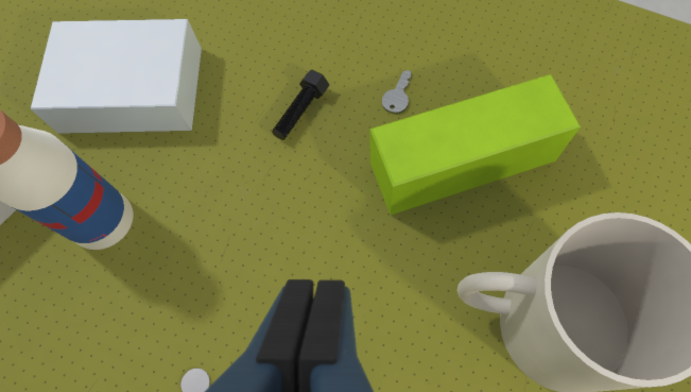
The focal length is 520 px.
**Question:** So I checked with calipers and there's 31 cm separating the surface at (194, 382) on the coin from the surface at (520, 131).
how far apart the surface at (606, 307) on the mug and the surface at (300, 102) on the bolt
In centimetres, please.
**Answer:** 31 cm

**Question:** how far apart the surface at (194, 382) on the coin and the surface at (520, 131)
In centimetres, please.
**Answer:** 31 cm

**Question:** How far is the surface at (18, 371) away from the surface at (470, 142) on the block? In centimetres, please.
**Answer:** 38 cm

